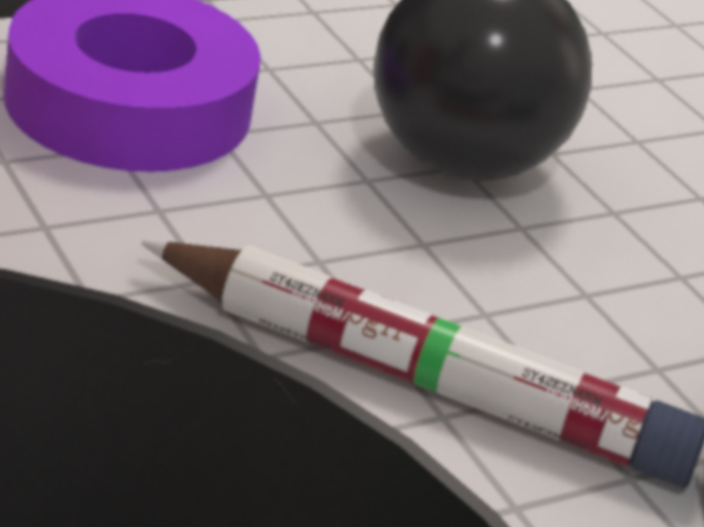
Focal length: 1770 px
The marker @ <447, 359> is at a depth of 38.1 centimeters.
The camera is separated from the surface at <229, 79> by 45 centimeters.
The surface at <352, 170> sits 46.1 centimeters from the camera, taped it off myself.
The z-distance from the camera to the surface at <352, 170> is 46.1 centimeters.
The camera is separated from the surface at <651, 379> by 40.9 centimeters.
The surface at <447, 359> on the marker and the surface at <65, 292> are 9.5 centimeters apart.
